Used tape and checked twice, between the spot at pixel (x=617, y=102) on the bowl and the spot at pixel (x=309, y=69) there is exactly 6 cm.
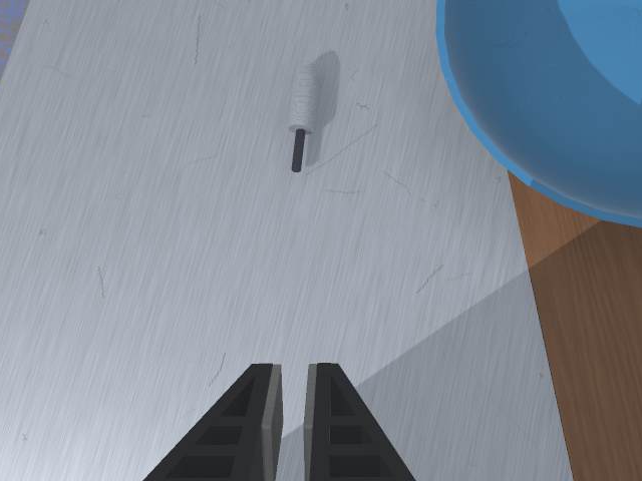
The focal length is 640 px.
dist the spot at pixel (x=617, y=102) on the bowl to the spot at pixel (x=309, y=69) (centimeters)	6
